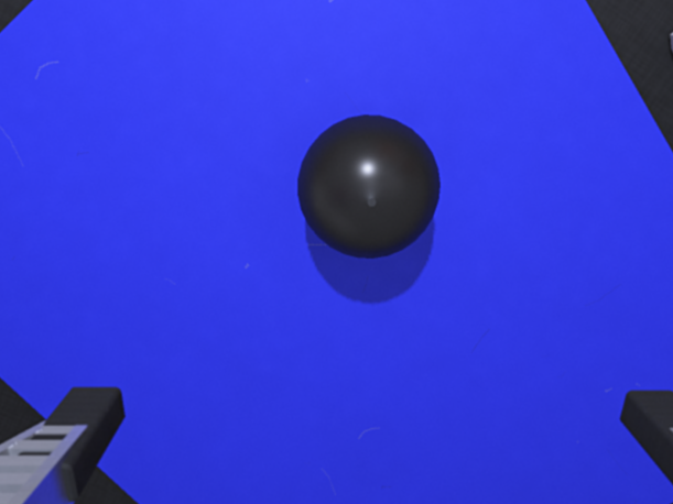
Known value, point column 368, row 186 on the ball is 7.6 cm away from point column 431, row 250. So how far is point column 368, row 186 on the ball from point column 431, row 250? Based on your figure, 7.6 cm.
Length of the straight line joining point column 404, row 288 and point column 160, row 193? It comes to 12.2 cm.
